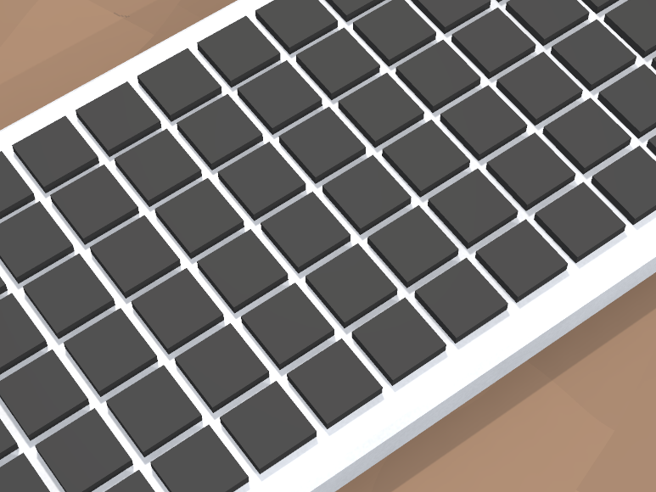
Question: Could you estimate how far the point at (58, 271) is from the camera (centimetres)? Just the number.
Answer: 37.7

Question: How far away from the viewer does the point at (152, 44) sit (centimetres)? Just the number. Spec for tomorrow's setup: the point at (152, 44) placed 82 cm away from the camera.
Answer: 43.5

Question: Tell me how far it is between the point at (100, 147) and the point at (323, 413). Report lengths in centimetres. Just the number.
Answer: 9.6

